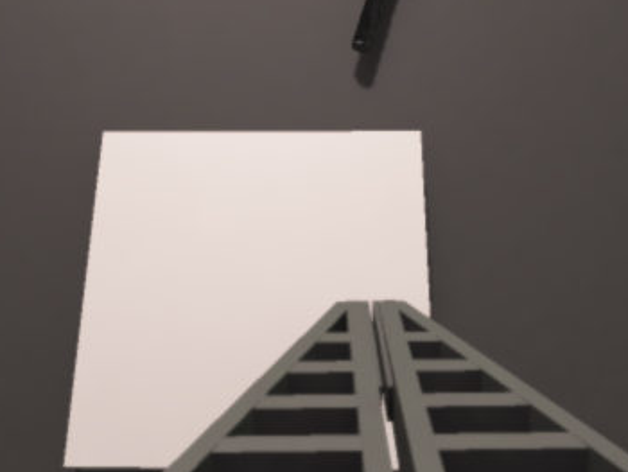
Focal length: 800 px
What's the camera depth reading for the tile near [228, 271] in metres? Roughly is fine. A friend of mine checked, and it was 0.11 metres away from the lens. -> 0.11 metres
